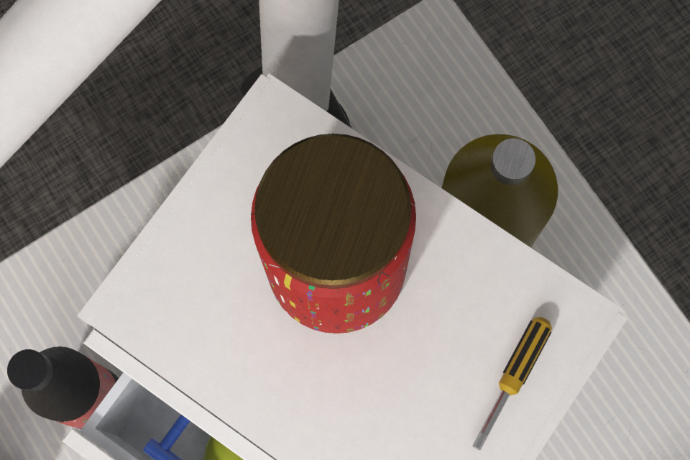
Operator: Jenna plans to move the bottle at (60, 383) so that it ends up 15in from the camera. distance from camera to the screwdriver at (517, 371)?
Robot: 29in
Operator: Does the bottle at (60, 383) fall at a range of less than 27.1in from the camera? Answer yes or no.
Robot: no
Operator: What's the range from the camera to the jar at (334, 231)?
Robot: 24.2in
